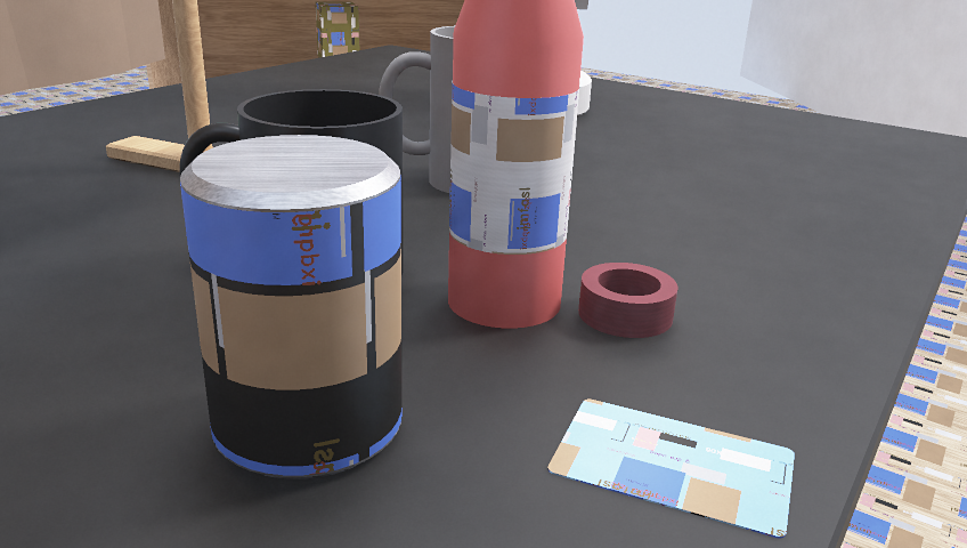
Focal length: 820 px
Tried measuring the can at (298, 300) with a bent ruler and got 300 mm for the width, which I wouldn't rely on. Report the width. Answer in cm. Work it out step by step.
Depth ≈ 28.6 cm
Opposite edges: (196, 312), (400, 301)
Apparent span = √((400 − 196)² + (312 − 301)²) = 204 px
Physical span = depth × apparent span / focal length = 28.6 × 204 / 820 = 7.1 cm
